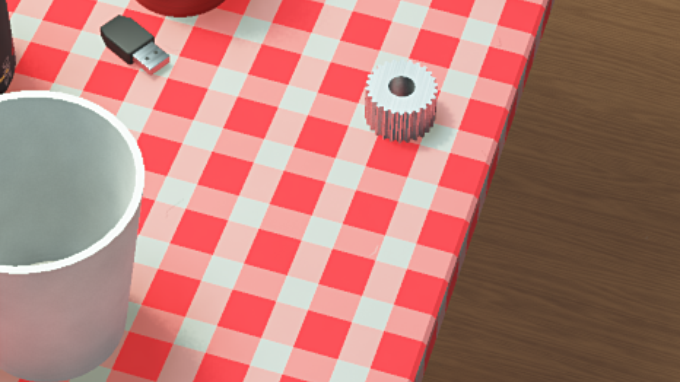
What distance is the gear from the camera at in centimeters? about 88.8 centimeters
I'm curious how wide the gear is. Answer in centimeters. about 3 centimeters
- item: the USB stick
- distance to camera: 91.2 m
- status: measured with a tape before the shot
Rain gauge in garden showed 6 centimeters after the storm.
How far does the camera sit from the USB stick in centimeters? It looks closer to 91.2 centimeters, so I'd double-check that 91.2 m.
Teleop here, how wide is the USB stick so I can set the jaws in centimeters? about 1.8 centimeters
